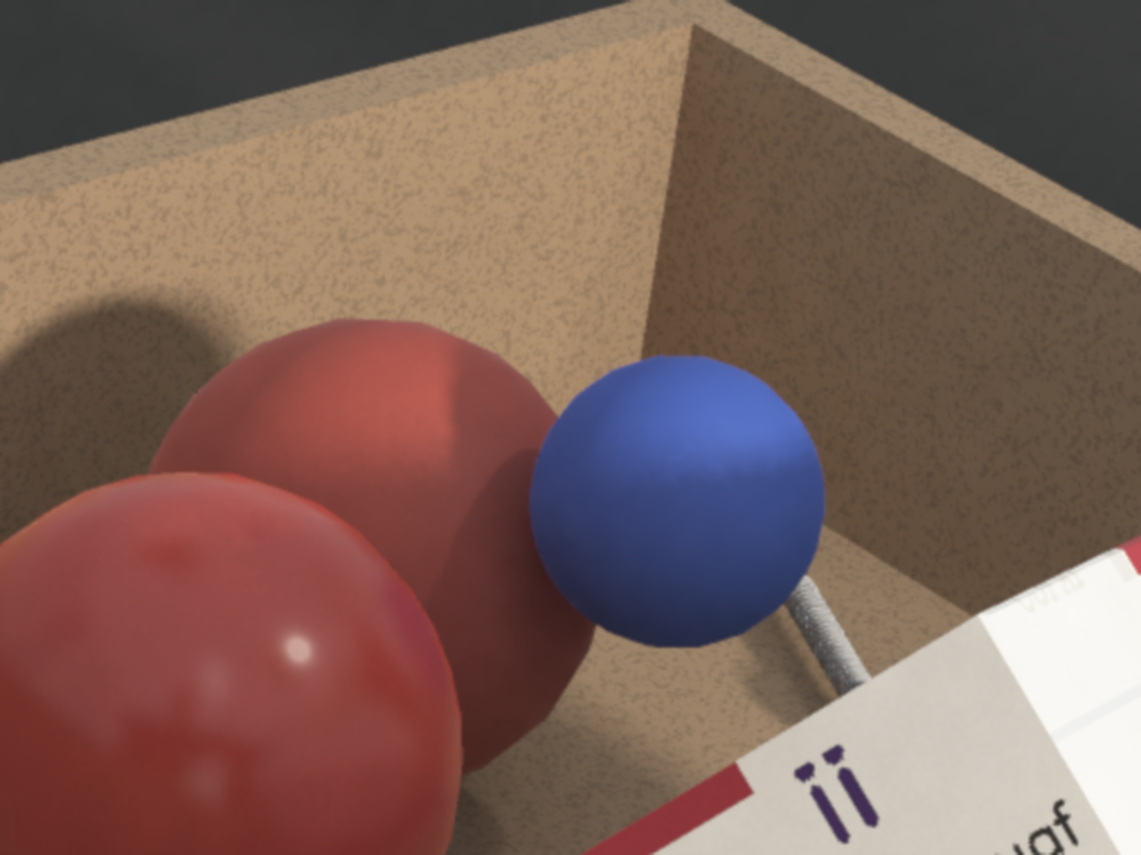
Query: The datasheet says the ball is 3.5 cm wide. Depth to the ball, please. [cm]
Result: 80.9 cm
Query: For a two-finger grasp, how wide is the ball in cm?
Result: 3.5 cm
